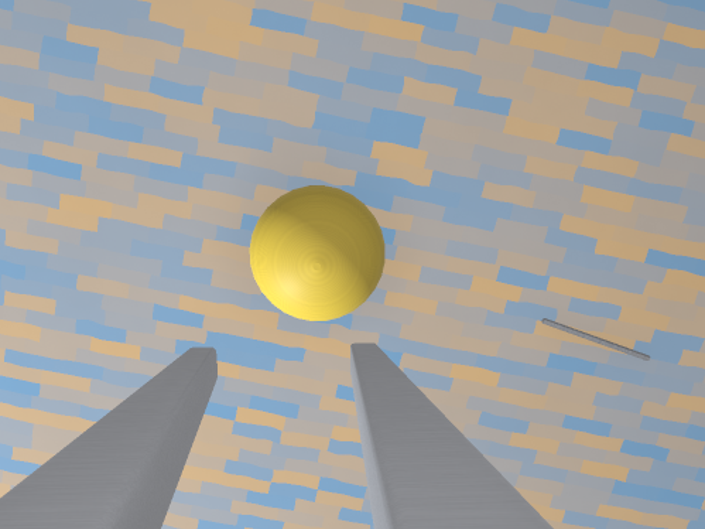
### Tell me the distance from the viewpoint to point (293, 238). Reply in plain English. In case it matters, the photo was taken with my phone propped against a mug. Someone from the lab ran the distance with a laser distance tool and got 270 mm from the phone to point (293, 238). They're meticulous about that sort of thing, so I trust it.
I'll go with the given 270 mm.

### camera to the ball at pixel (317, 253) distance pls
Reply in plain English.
The depth is 268 mm.

